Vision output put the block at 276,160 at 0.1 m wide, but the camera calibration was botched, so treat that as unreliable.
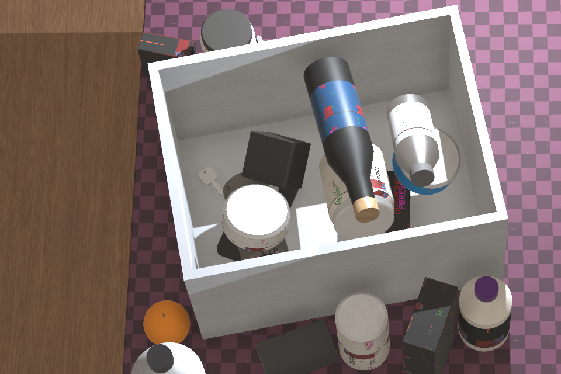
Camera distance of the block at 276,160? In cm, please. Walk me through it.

Physical size ≈ 7.9 cm
Edges: (246, 154), (306, 166)
Apparent size = √((306 − 246)² + (166 − 154)²) = 61 px
Focal length ≈ 2040 px
Depth = focal length × physical size / apparent size = 2040 × 7.9 / 61 = 264.2 cm
